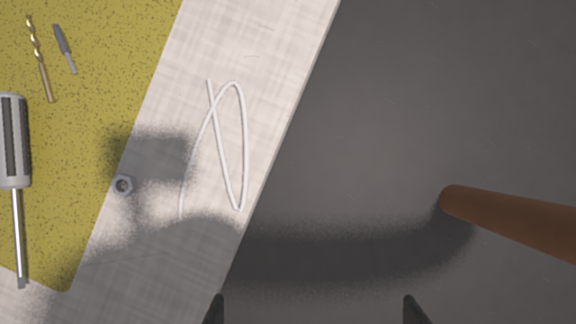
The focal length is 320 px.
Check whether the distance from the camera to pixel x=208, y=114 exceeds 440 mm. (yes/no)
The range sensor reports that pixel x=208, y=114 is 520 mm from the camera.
Yes.
